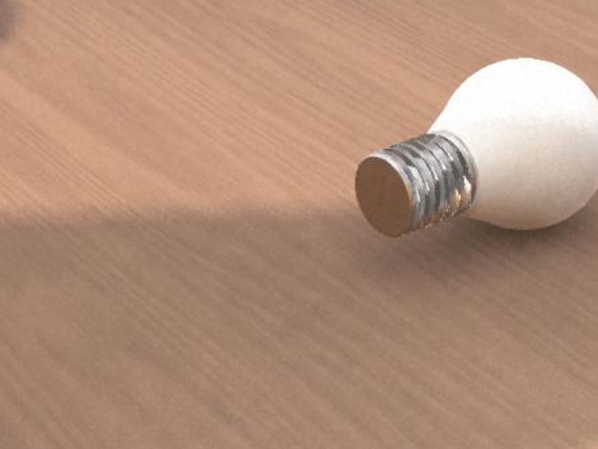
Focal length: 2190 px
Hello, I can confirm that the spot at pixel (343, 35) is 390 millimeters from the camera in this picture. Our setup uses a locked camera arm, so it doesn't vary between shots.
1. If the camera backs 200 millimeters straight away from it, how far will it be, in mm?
590 millimeters
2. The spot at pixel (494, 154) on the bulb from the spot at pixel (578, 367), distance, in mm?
36 millimeters
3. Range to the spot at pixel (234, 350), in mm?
282 millimeters
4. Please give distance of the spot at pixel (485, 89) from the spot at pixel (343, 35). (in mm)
89 millimeters
